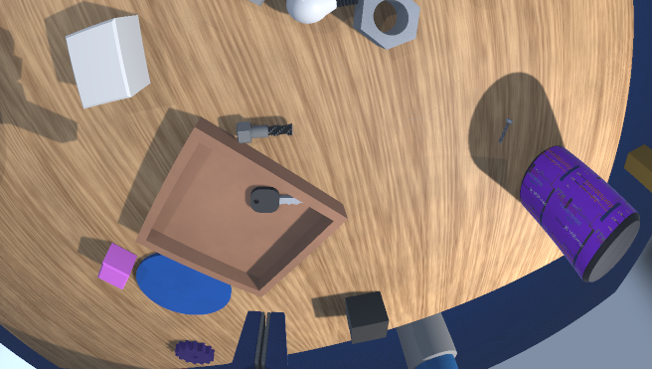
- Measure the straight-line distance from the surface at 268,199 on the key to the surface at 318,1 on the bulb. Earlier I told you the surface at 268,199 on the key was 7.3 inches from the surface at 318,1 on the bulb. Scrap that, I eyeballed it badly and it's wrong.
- ~5.2 inches
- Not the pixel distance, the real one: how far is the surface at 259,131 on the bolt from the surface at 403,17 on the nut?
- ~4.3 inches
